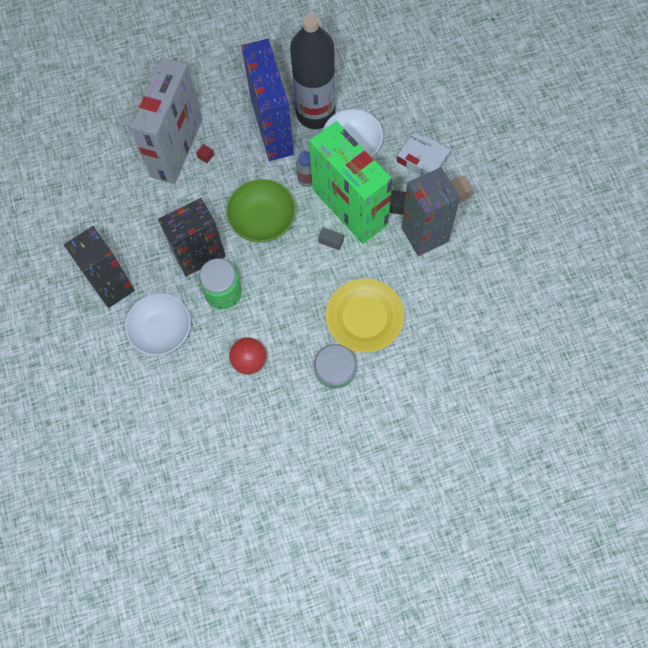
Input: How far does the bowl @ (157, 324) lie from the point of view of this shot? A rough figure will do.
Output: I'd estimate 6 ft.
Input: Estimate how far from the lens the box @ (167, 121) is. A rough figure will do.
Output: 6 ft.
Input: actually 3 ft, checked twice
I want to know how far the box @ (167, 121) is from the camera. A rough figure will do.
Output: 3 ft, going by the figure you gave.
